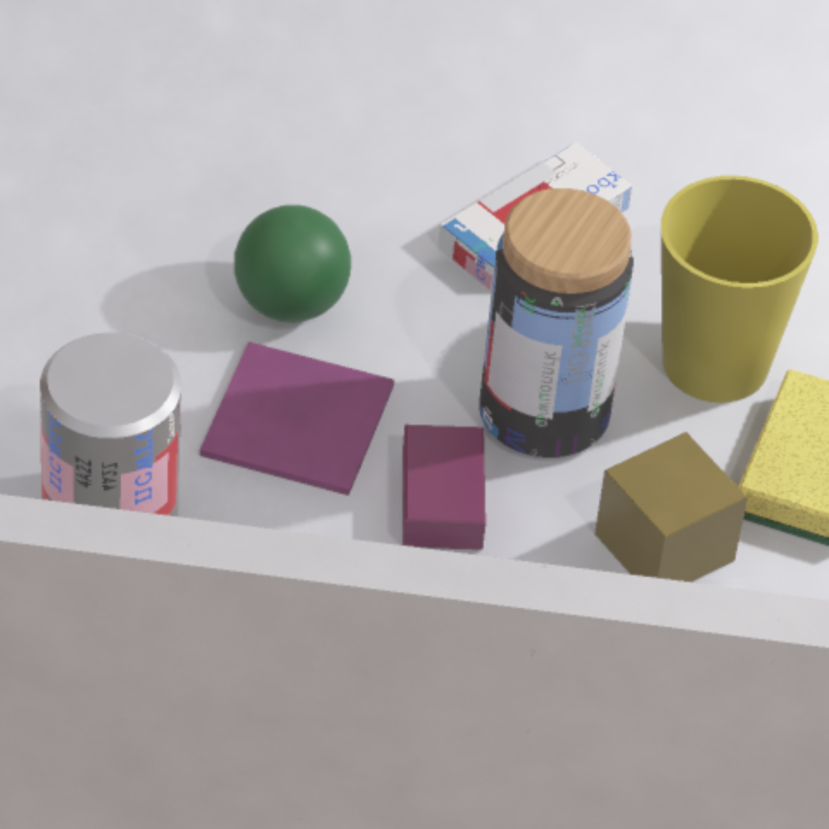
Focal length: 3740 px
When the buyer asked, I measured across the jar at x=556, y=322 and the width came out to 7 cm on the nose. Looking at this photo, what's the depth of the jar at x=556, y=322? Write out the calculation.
Actual size ≈ 7.0 cm, as given
Opposite edges: (488, 315), (622, 330)
Size in the image = √((622 − 488)² + (330 − 315)²) = 135 px
Depth = focal length × actual size / size in the image = 3740 × 7.0 / 135 = 193.9 cm
